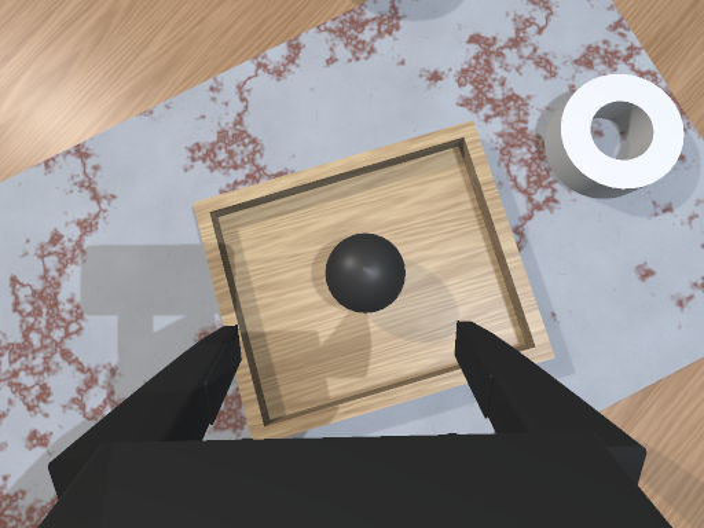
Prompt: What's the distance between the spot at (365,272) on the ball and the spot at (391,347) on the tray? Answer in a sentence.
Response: A string stretched from the spot at (365,272) on the ball to the spot at (391,347) on the tray would measure 5.6 cm.

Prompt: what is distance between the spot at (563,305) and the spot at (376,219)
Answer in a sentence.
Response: A straight line from the spot at (563,305) to the spot at (376,219) would be 11.2 cm long.

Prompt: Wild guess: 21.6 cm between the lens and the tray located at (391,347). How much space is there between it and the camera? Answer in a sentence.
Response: The tray located at (391,347) is at a depth of 21.4 cm.

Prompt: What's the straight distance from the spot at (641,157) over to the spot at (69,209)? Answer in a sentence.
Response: The distance from the spot at (641,157) to the spot at (69,209) is 31.5 cm.

